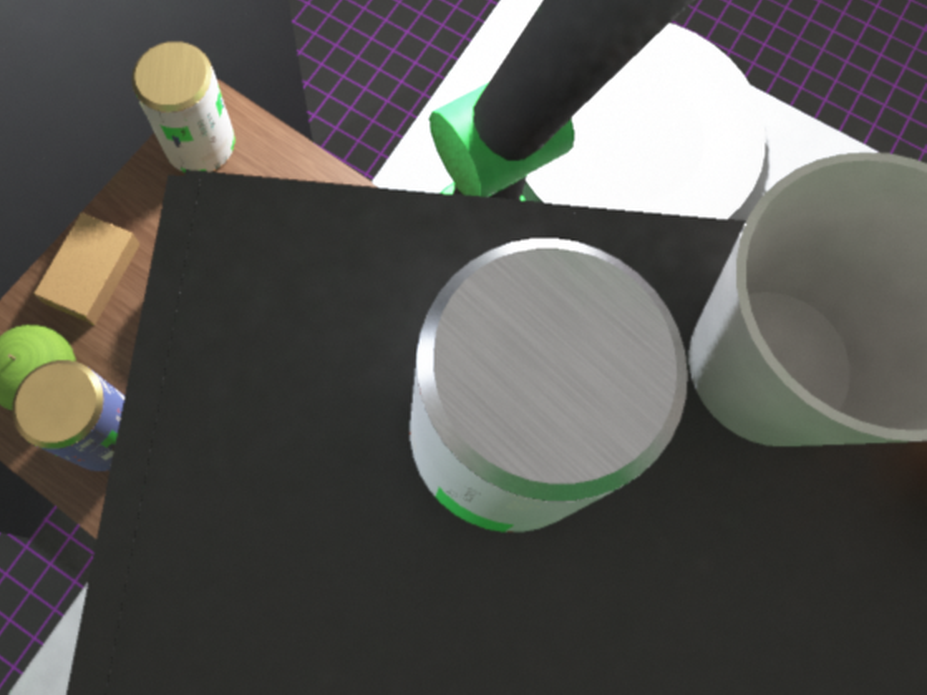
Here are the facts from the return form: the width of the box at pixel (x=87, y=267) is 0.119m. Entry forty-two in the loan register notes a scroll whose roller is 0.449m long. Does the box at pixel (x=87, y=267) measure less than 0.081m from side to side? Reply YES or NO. NO
